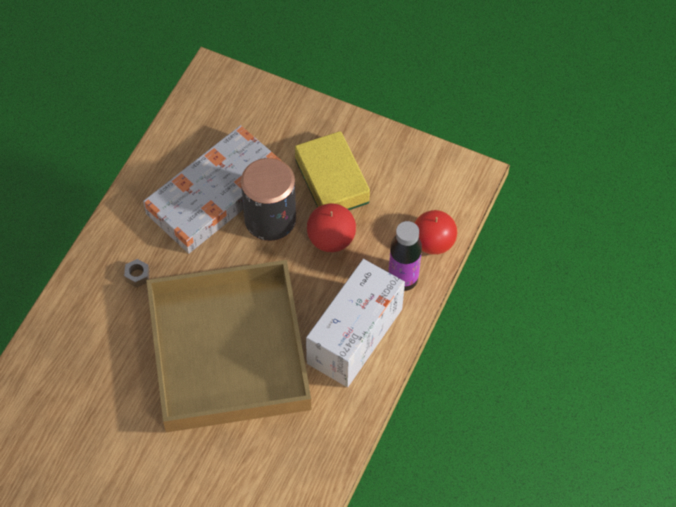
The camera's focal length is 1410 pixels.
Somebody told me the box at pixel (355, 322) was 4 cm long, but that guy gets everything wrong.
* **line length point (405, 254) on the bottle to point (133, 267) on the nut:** 39 cm
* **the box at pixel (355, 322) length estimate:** 16 cm
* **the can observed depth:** 192 cm
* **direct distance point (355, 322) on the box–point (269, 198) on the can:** 21 cm
